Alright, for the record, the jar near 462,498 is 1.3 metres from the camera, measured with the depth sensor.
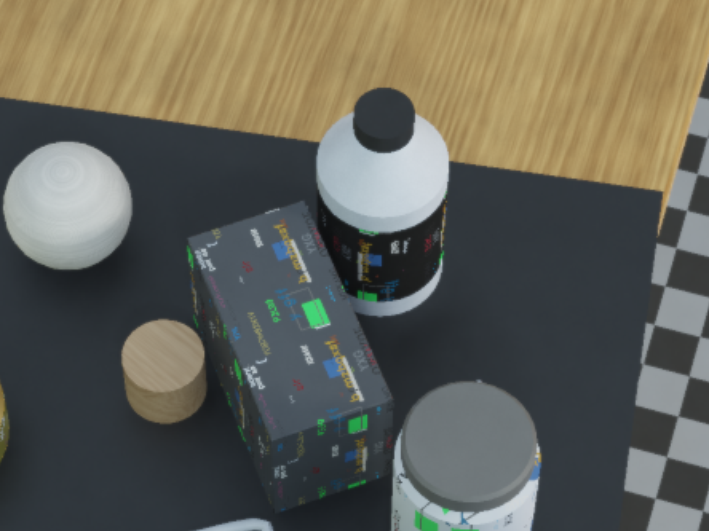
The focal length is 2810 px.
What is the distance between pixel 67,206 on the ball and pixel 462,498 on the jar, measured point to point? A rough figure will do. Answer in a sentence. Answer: I get 0.3 metres.
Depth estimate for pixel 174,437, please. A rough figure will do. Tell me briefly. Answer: Depth: 1.5 metres.
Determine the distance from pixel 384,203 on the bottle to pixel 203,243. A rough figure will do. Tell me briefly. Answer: 0.1 metres
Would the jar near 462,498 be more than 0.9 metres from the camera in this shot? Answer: yes
